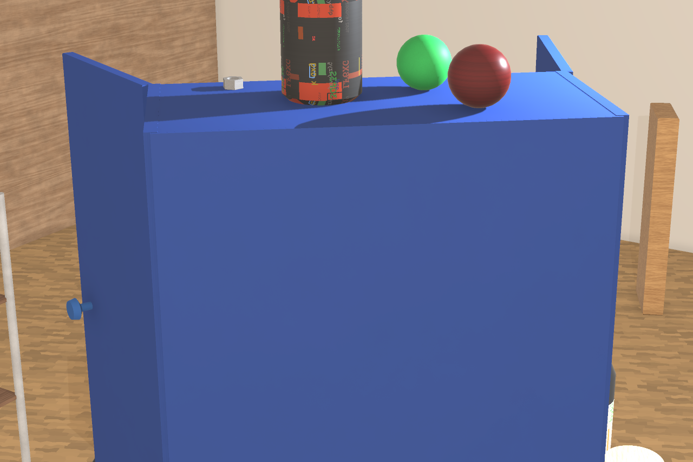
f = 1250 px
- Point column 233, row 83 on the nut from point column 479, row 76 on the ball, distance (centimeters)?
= 26.9
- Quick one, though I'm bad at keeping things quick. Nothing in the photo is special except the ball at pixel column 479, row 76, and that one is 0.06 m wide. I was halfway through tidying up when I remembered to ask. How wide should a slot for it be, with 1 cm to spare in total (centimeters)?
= 7
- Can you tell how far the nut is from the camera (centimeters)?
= 128.8
